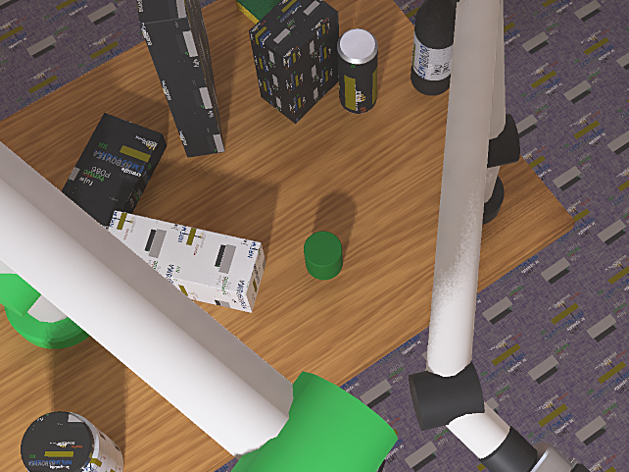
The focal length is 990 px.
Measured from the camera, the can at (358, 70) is 128cm away.
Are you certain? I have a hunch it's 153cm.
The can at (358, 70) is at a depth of 128cm.
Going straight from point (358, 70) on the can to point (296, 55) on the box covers 9cm.
